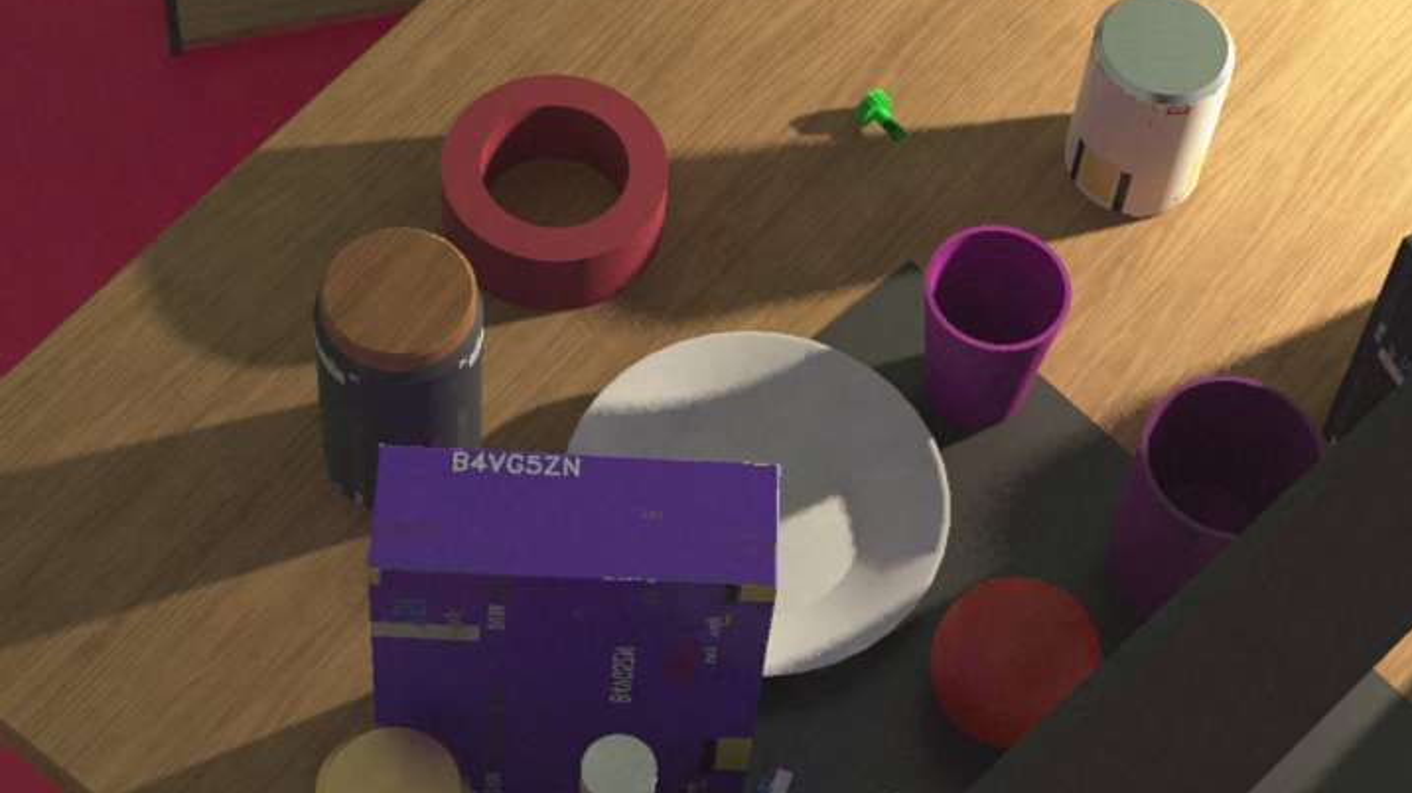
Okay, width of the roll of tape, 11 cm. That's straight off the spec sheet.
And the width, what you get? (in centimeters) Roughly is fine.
11 cm.

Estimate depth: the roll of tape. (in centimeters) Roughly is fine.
About 174 cm.

